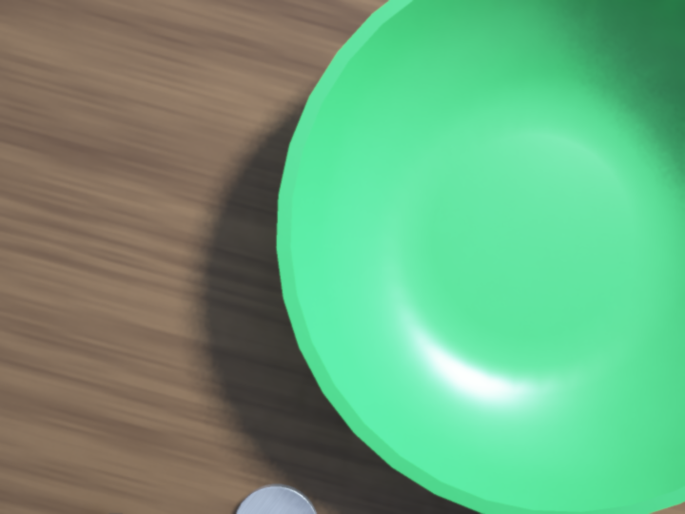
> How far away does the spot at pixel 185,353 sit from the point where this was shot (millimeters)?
Approx. 140 mm
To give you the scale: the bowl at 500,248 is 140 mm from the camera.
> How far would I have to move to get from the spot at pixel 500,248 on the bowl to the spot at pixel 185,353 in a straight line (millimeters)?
Approx. 89 mm
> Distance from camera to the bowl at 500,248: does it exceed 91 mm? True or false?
True
